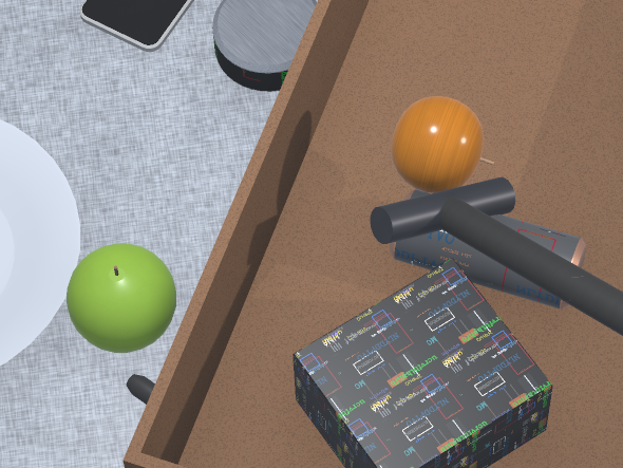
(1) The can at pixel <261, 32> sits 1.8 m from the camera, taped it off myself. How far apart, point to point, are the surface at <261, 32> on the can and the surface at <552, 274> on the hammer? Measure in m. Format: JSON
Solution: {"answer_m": 0.34}
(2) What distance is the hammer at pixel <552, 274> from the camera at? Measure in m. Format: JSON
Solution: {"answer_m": 1.58}
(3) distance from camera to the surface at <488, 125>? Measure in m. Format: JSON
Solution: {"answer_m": 1.79}
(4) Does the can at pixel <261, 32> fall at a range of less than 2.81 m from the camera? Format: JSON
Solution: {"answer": true}
